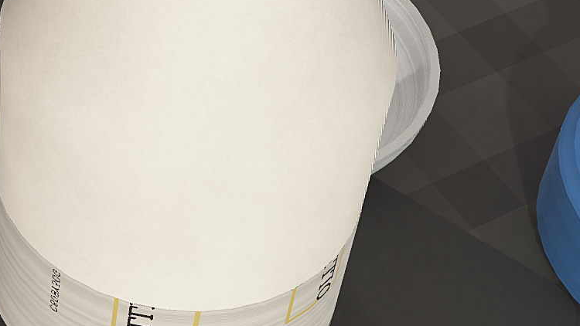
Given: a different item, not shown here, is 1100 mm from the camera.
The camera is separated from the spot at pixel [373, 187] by 580 mm.
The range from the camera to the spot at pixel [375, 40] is 335 mm.
